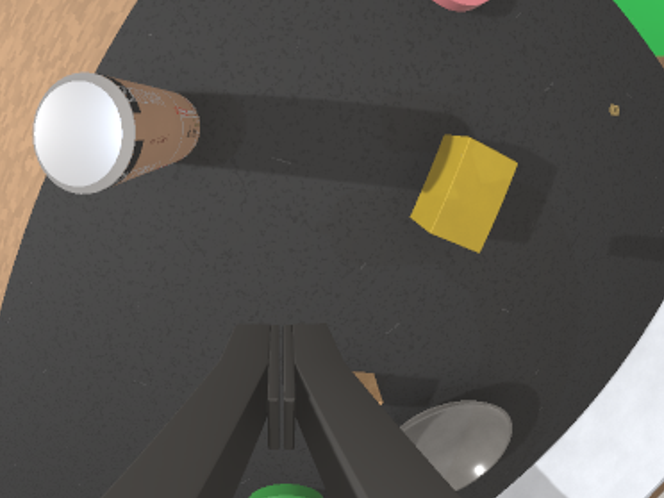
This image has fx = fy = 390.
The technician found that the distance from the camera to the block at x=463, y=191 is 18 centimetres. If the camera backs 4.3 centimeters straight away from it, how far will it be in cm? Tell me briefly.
That would be 22.3 centimeters.

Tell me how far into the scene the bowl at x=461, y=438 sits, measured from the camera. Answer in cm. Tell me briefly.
The depth is 27.7 centimeters.

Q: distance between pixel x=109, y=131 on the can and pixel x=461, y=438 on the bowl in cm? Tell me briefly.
Straight line: 31.1 centimeters.

